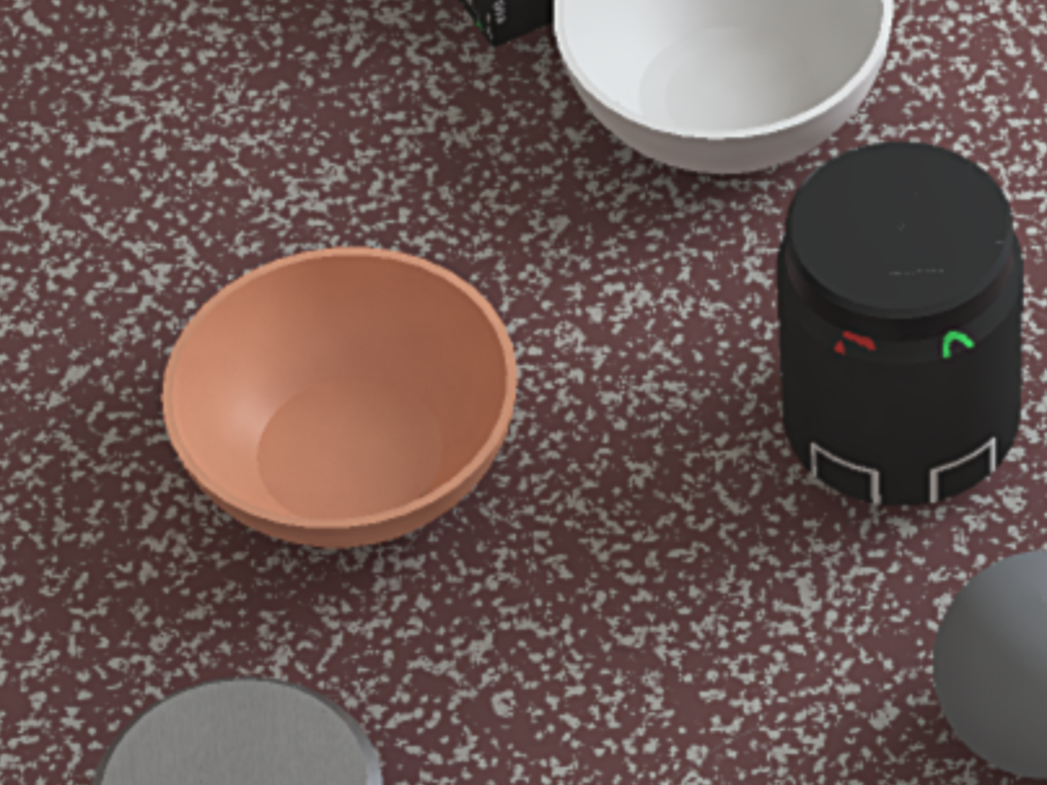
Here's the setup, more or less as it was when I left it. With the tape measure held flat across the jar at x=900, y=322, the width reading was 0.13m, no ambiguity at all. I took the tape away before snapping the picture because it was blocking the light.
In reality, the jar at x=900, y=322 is 0.13m wide.
